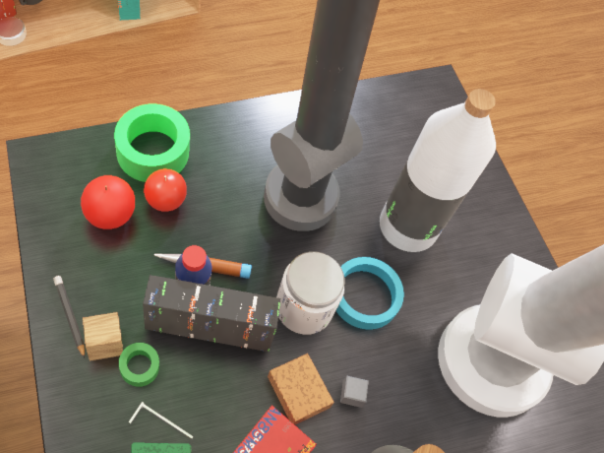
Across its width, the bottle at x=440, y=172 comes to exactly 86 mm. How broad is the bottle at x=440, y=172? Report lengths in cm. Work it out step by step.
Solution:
Physical size = 8.6 cm (your figure)
Answer: 8.6 cm
